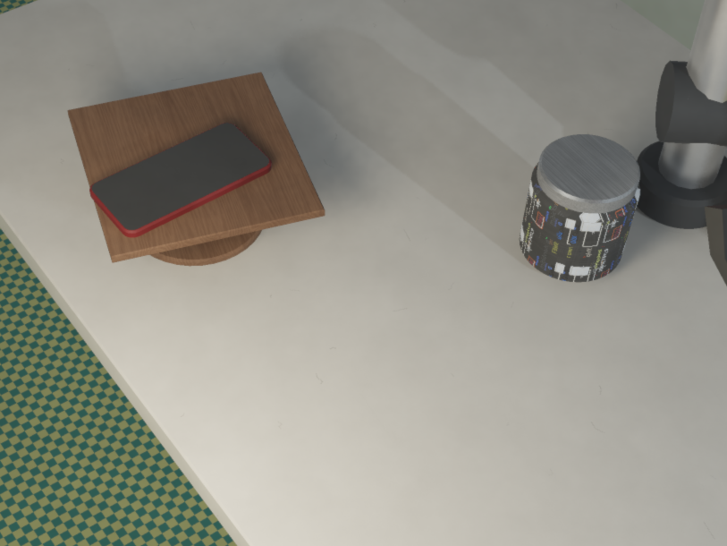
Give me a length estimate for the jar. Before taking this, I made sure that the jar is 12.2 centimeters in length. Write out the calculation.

Actual size = 12.2 cm (as stated)
So the length is 12.2 cm.
